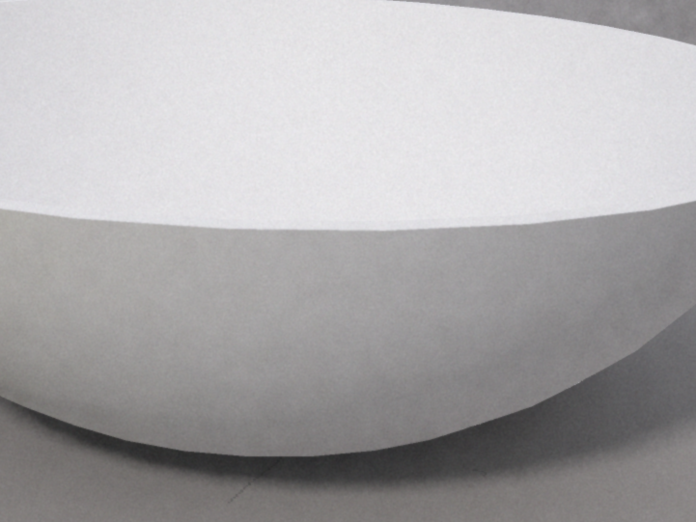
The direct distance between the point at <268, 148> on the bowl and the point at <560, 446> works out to 118 mm.
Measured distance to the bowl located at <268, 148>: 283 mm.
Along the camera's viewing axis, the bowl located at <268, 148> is 283 mm out.
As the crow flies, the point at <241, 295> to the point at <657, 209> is 48 mm.
